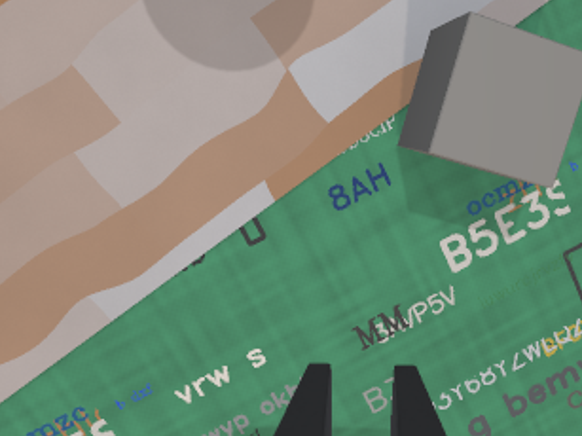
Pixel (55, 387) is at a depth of 23.4 cm.
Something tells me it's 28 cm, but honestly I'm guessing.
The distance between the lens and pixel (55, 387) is 23.4 cm.
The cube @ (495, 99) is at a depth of 18 cm.
